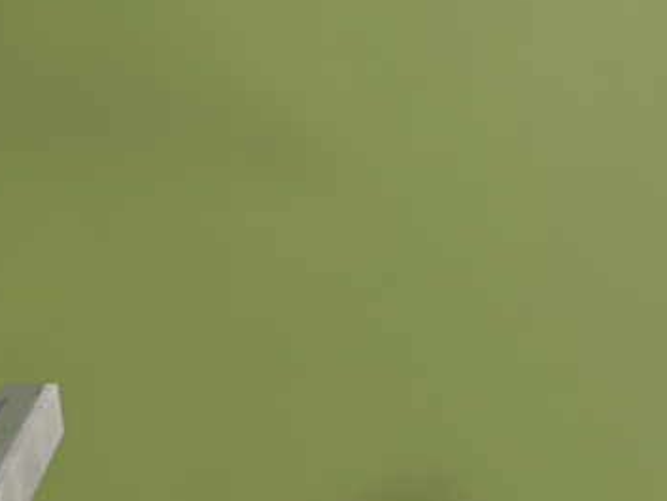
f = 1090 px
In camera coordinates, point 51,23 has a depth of 15.6cm.
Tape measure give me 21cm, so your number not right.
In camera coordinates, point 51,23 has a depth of 21cm.
